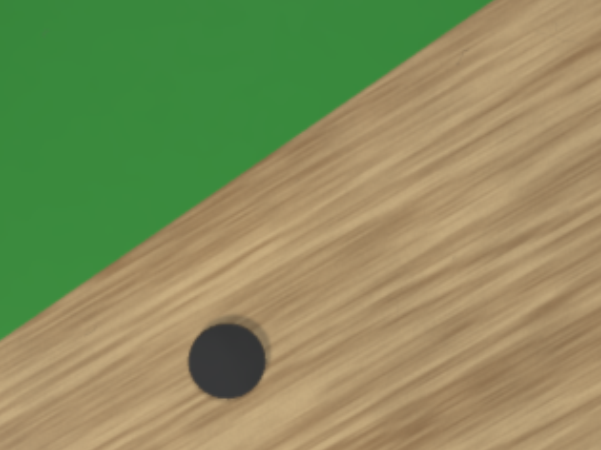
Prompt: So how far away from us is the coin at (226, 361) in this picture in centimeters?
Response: Approximately 18.3 centimeters

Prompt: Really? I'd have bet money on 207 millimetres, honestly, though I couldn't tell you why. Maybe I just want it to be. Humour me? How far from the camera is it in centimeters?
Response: Approximately 18.3 centimeters

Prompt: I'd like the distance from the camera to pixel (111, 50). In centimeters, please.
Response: Approximately 17.6 centimeters

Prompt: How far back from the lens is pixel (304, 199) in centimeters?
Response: Approximately 18.3 centimeters

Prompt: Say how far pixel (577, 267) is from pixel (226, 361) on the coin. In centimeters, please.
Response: Approximately 9.4 centimeters

